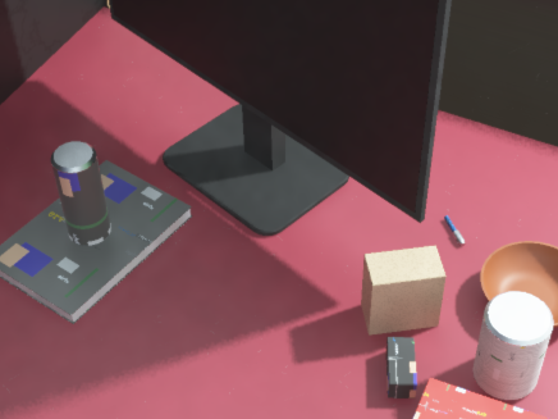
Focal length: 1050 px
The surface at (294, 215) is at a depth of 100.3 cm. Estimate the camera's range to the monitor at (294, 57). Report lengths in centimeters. 90.2 cm
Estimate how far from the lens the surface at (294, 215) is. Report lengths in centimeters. 100.3 cm
